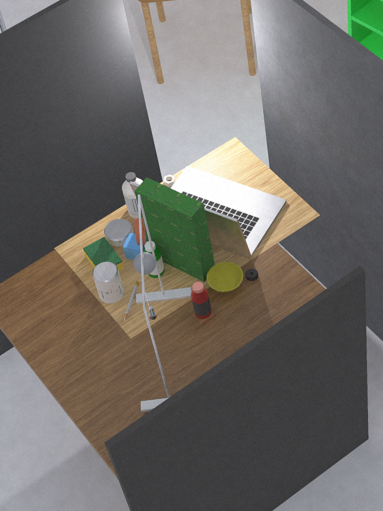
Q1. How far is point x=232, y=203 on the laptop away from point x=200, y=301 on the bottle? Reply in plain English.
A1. Looks like 0.42 m.

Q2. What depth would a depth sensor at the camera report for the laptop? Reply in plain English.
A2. It's about 3.56 m away.

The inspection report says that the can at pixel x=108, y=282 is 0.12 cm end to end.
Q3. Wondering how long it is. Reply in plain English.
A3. 0.12 cm can't be right. It looks like about 0.12 m.

